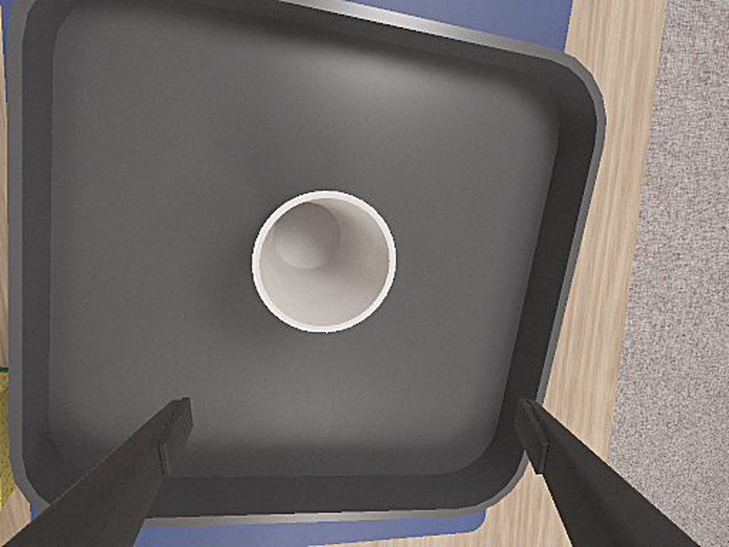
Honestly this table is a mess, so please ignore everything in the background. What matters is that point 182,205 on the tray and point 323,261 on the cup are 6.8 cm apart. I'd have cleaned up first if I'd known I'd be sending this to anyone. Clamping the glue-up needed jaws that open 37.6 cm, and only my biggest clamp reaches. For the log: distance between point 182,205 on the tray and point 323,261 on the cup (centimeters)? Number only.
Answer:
6.8
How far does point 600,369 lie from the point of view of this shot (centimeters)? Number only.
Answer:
30.1
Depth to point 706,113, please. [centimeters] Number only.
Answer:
83.9
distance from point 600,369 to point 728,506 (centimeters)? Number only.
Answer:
109.4
